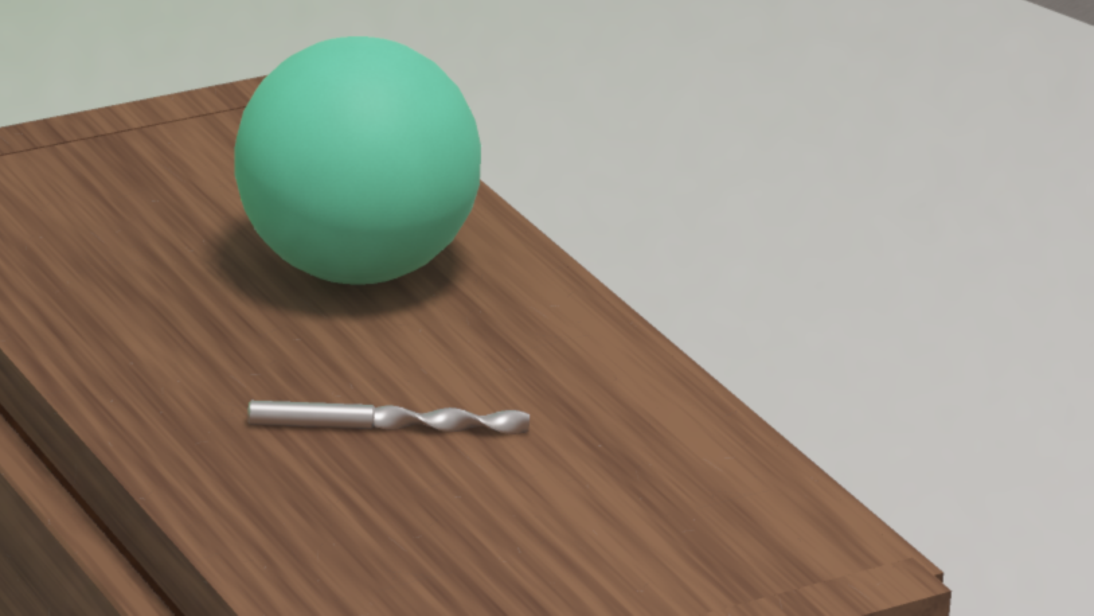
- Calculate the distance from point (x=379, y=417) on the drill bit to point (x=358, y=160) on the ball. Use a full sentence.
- A straight line from point (x=379, y=417) on the drill bit to point (x=358, y=160) on the ball would be 73 millimetres long.
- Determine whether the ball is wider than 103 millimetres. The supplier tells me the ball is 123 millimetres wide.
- yes
